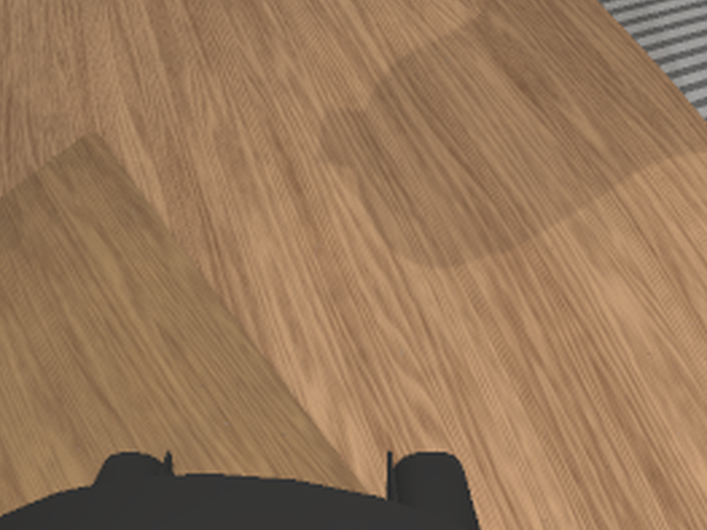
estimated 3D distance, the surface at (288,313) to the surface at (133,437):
8 centimeters
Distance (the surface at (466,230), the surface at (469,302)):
4 centimeters
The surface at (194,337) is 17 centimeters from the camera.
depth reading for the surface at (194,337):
17 centimeters
